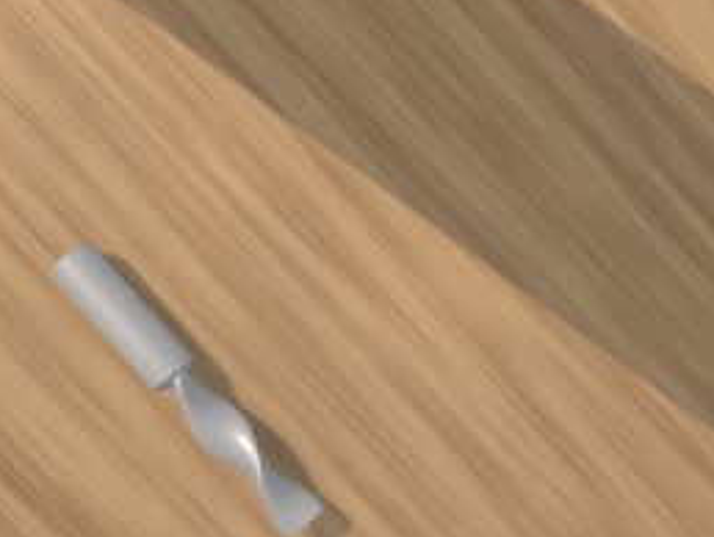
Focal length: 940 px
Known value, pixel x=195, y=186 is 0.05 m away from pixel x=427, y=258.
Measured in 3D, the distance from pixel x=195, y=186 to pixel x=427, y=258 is 0.05 m.
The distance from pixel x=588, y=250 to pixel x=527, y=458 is 0.05 m.
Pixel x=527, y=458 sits 0.2 m from the camera.
